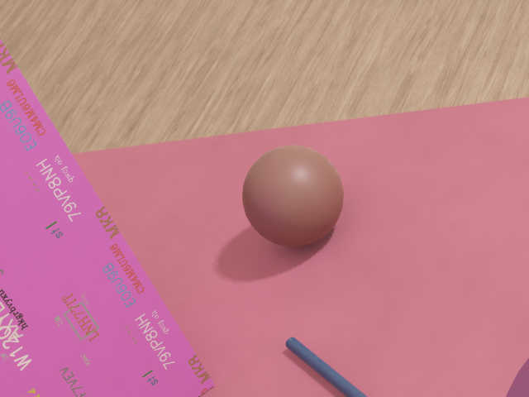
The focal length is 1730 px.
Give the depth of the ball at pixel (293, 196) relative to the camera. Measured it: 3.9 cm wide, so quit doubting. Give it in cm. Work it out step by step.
True size = 3.9 cm (given)
Edges: (257, 160), (328, 231)
Size in pixels = sqrt((328 - 257)^2 + (231 - 160)^2) = 100 px
Distance = focal length * true size / size in pixels = 1730 * 3.9 / 100 = 67.5 cm
